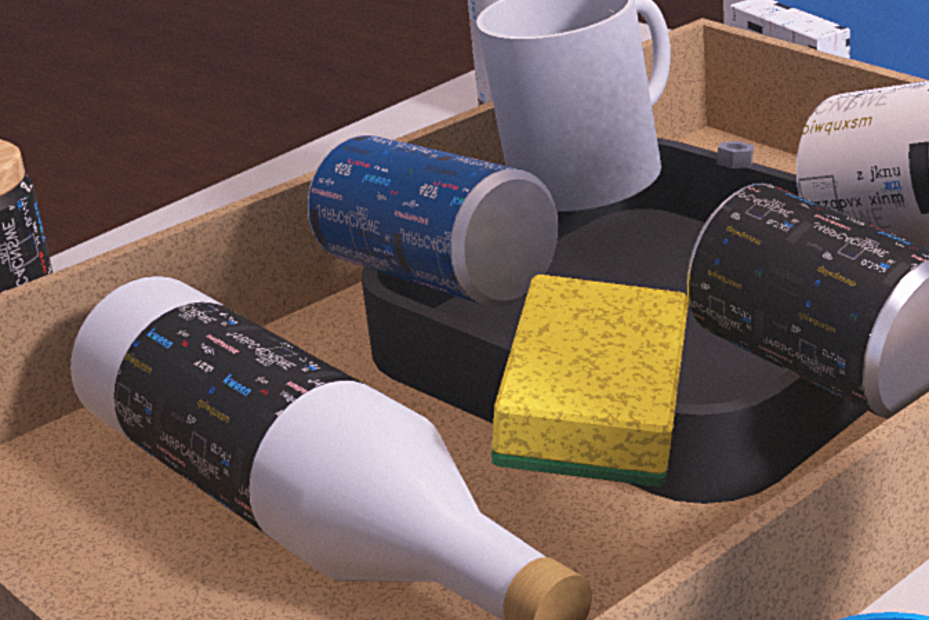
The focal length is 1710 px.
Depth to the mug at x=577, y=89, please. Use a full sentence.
The mug at x=577, y=89 sits 35.2 in from the camera.

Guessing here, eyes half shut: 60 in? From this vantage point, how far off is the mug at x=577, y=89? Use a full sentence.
The distance from the camera to the mug at x=577, y=89 is 35.2 in.

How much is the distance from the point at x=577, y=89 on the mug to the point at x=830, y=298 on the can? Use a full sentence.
The straight-line distance between the point at x=577, y=89 on the mug and the point at x=830, y=298 on the can is 9.2 in.

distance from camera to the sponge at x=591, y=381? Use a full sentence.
The sponge at x=591, y=381 is at a depth of 27.8 in.

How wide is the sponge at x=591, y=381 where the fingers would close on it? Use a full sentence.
The sponge at x=591, y=381 has a width of 2.8 in.

